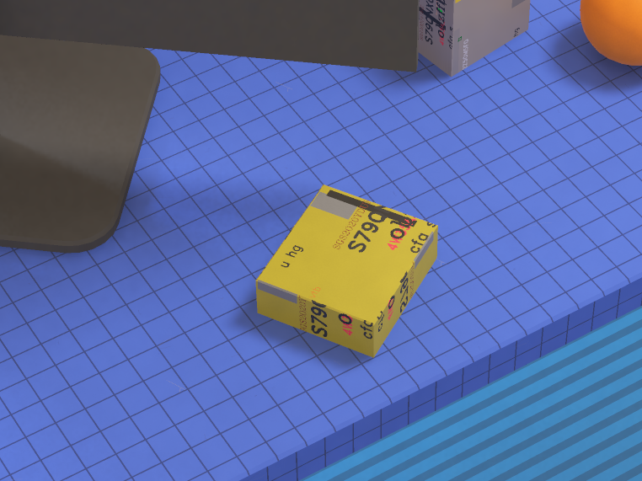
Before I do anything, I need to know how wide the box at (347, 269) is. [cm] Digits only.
7.7
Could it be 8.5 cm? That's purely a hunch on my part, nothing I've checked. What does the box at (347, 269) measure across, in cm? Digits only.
7.7
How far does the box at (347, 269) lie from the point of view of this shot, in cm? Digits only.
116.9
